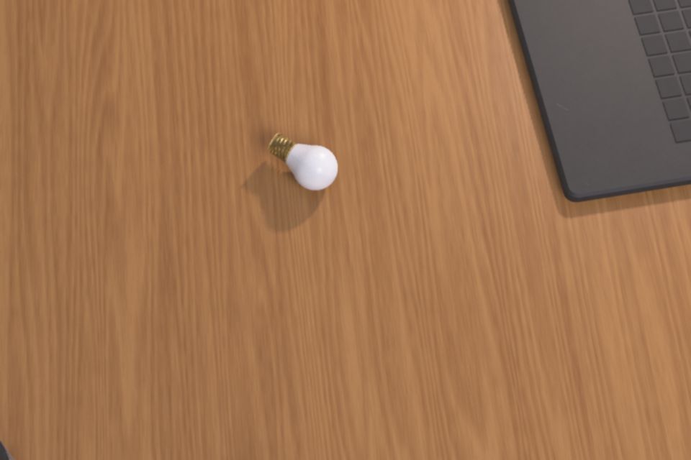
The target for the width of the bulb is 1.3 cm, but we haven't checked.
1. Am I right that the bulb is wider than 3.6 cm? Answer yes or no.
no
